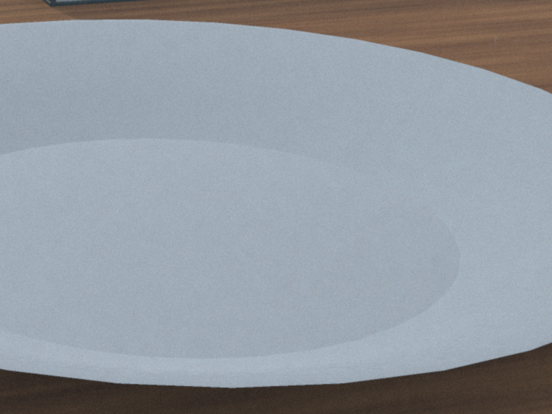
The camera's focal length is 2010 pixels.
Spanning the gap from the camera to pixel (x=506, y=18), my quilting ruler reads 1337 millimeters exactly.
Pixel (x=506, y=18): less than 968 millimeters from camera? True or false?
False
